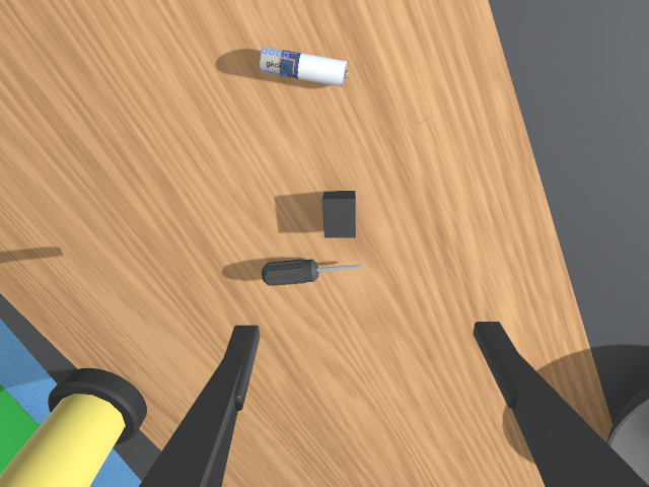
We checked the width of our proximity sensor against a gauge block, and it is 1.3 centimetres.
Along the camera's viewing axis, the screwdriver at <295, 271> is 28.6 centimetres out.
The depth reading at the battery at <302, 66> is 22.5 centimetres.
